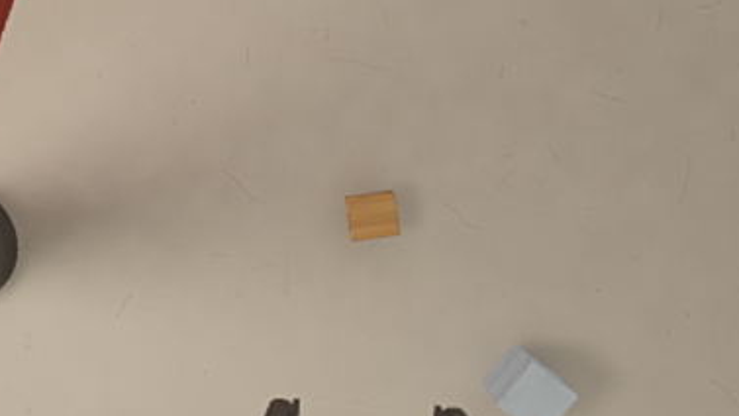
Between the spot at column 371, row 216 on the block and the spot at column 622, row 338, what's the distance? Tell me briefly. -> Straight line: 0.208 meters.
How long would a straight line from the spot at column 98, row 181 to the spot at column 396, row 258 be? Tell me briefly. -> Approximately 0.223 meters.
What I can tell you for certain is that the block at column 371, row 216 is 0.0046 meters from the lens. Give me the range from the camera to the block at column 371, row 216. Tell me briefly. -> Roughly 0.378 meters. The 0.0046 meters figure must have the wrong number or unit.
